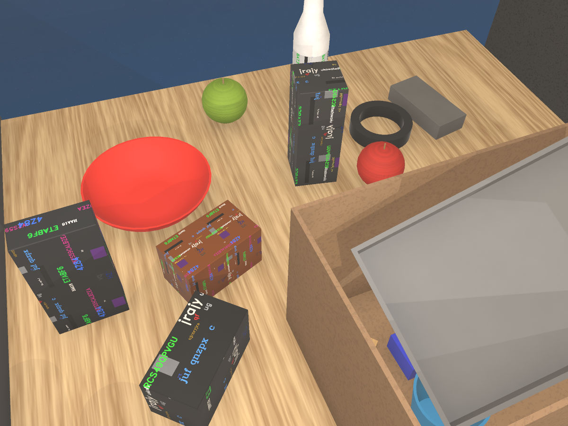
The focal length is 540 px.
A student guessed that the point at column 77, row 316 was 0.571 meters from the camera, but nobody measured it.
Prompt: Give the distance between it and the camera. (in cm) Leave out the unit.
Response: 66.8

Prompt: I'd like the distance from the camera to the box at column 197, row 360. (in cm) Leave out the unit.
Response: 58

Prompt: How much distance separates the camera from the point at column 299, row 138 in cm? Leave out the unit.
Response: 77.5

